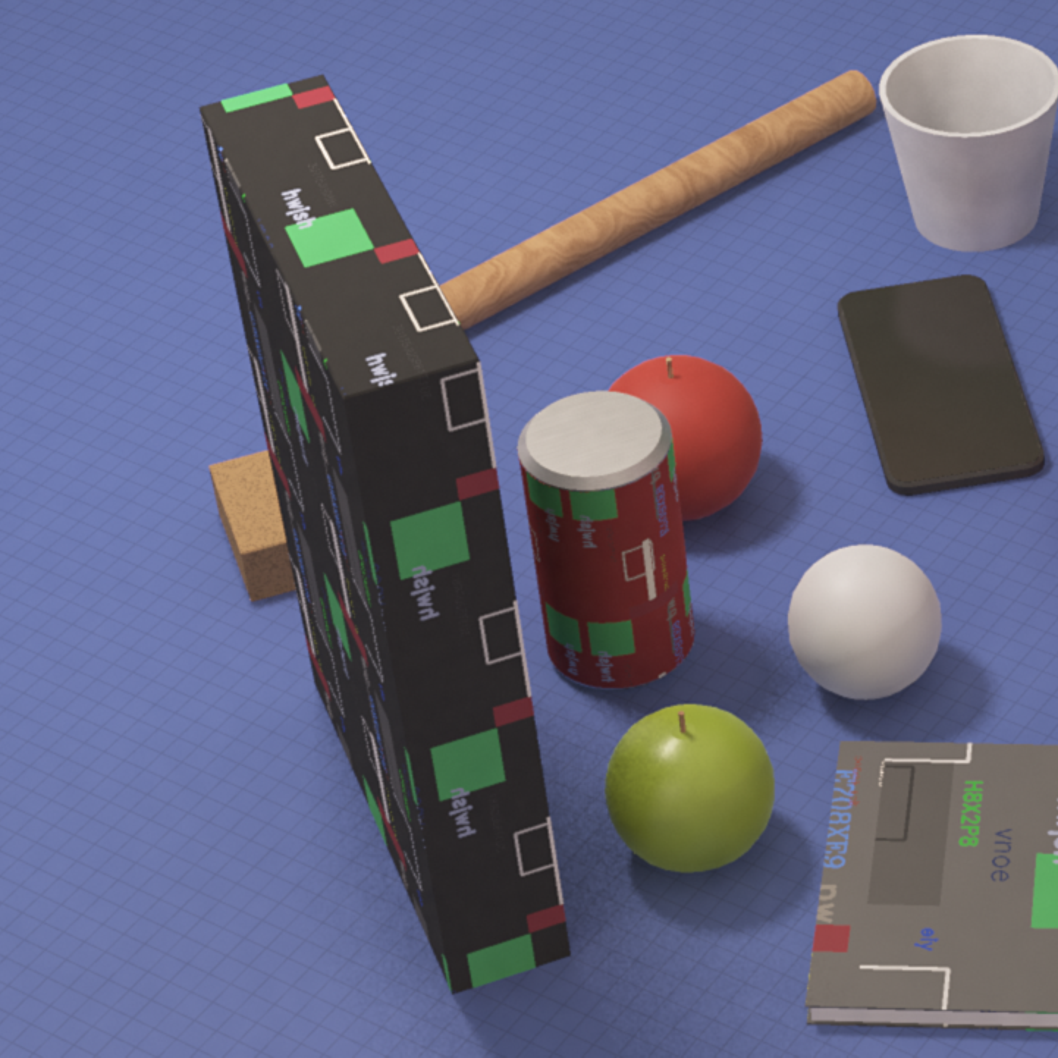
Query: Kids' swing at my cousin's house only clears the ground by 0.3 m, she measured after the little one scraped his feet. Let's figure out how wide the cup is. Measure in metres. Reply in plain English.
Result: roughly 0.08 m
